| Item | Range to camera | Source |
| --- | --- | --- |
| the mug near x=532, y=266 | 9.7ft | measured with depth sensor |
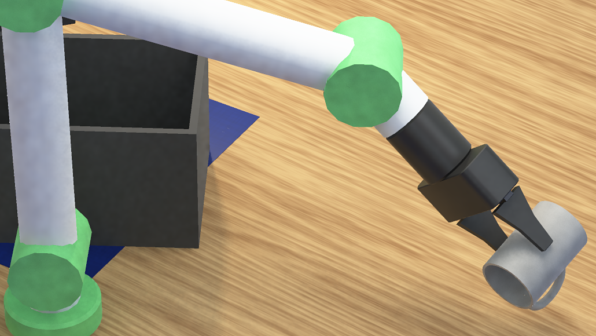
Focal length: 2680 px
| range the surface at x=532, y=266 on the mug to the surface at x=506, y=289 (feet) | 0.2 |
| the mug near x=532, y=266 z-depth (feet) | 9.7 |
